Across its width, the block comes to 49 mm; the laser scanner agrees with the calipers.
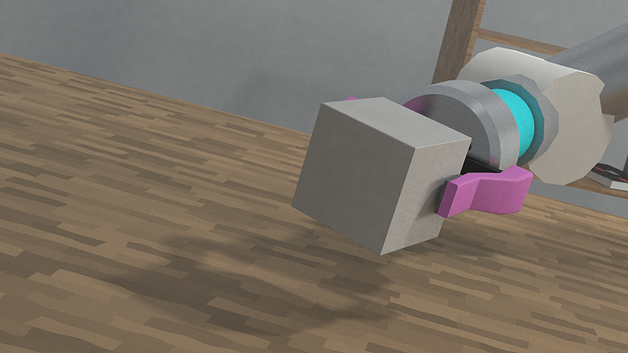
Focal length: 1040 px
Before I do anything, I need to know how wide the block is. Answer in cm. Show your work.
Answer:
Physical size ≈ 4.9 cm (your figure)
Answer: 4.9 cm
